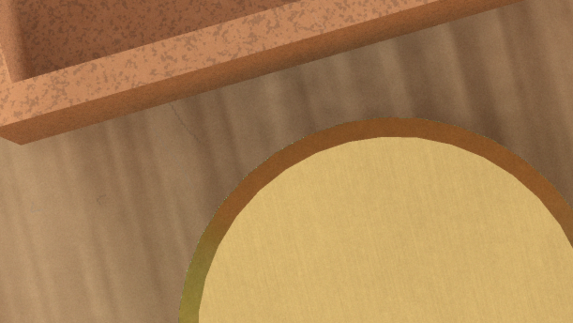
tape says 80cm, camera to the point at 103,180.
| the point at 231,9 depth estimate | 79.8cm |
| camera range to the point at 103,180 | 80cm |
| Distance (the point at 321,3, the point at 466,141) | 5.5cm |
